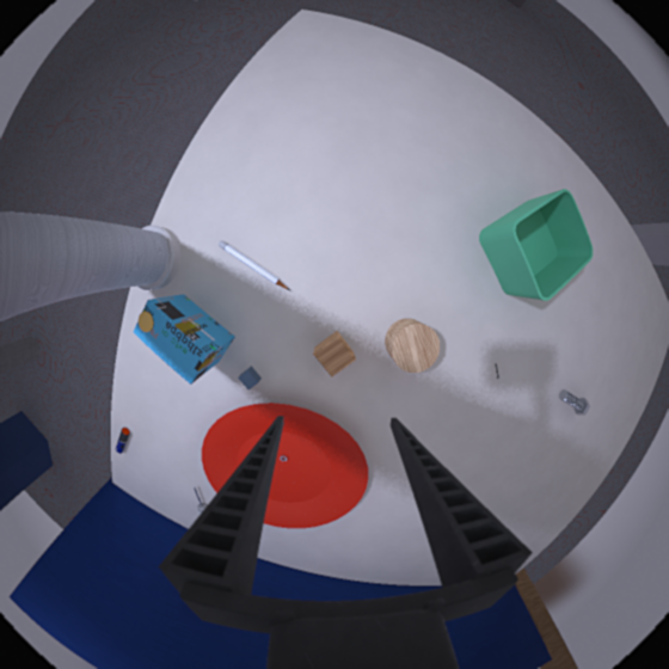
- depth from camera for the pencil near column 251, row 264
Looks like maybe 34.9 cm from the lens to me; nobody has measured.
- About 31.1 cm
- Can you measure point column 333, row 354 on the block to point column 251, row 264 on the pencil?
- About 14.7 cm
